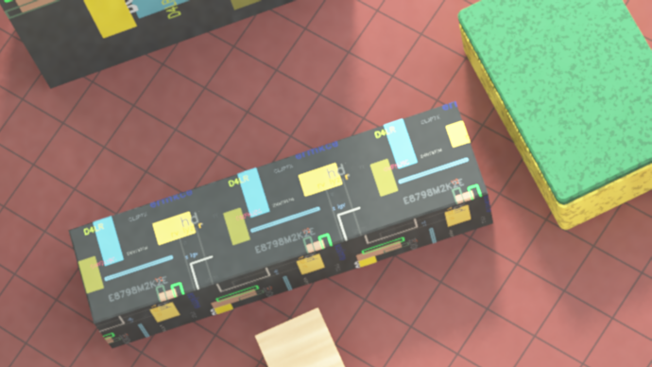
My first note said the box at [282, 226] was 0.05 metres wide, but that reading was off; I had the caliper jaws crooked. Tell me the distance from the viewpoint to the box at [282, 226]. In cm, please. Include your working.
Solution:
Actual span ≈ 5.8 cm
Opposite edges: (260, 167), (300, 286)
Span in the image = sqrt((300 - 260)^2 + (286 - 167)^2) = 126 px
Focal length ≈ 2300 px
Depth = focal length * actual span / span in the image = 2300 * 5.8 / 126 = 105.9 cm
